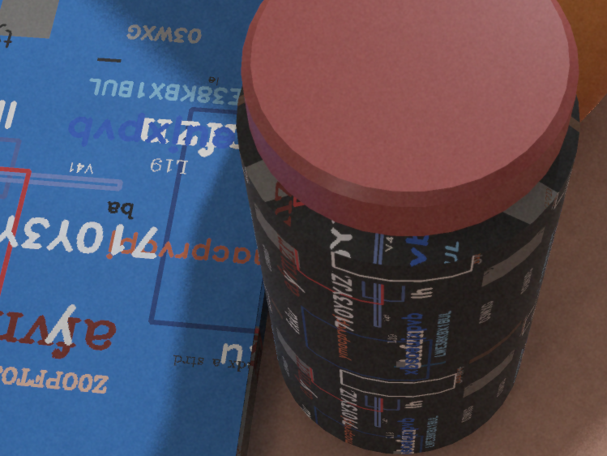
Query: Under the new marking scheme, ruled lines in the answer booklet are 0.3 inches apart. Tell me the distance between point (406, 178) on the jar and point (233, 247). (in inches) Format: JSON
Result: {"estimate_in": 5.6}
